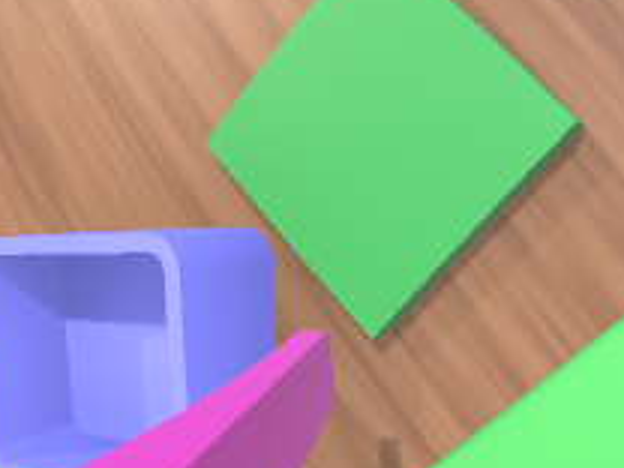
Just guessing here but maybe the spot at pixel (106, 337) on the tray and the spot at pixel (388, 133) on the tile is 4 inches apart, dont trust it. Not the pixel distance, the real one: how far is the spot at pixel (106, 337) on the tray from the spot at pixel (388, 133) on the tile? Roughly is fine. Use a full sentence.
The Euclidean distance from the spot at pixel (106, 337) on the tray to the spot at pixel (388, 133) on the tile measures 5 inches.
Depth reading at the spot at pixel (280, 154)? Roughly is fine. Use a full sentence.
Seen from the camera, the spot at pixel (280, 154) lies at a depth of 8 inches.
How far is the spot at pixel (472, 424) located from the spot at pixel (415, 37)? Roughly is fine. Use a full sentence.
The direct distance between the spot at pixel (472, 424) and the spot at pixel (415, 37) works out to 4 inches.
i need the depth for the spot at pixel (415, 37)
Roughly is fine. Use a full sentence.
Seen from the camera, the spot at pixel (415, 37) lies at a depth of 8 inches.
